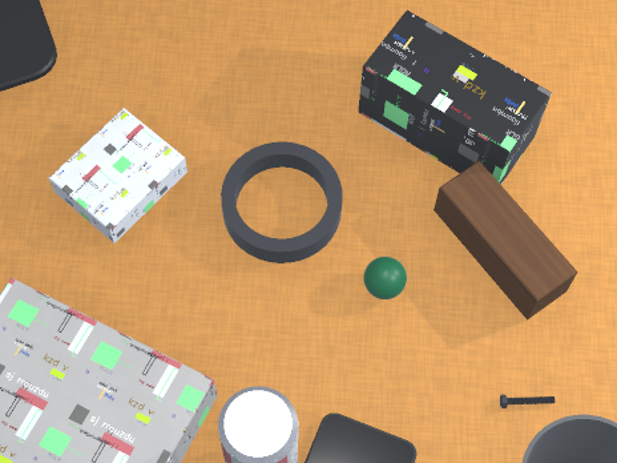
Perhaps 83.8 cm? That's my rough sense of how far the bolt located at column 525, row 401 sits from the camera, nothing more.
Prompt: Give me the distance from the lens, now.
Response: About 93.2 cm

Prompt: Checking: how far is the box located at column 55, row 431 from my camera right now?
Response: About 87.6 cm

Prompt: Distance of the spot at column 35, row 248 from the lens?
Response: About 98.5 cm

